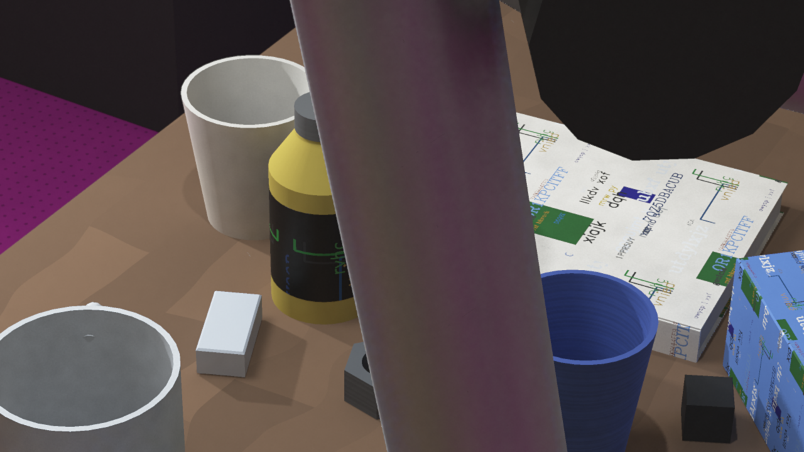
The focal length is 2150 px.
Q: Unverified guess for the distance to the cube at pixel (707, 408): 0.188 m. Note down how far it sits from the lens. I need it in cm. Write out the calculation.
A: Actual size ≈ 2.6 cm
Endpoints: (681, 407), (733, 410)
Apparent size = √((733 − 681)² + (410 − 407)²) = 52 px
Depth = focal length × actual size / apparent size = 2150 × 2.6 / 52 = 107.5 cm
